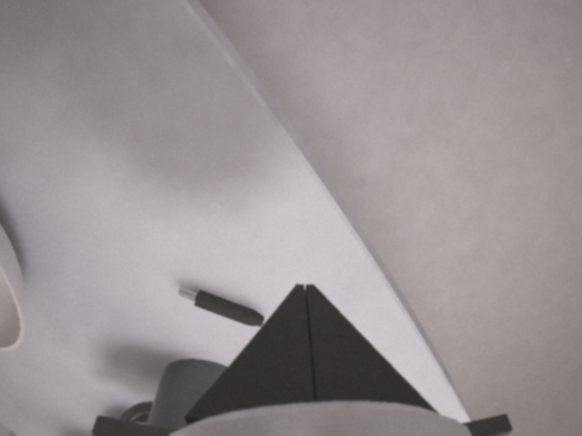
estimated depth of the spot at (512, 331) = 1253 mm
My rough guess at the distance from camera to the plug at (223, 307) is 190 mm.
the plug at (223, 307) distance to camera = 191 mm
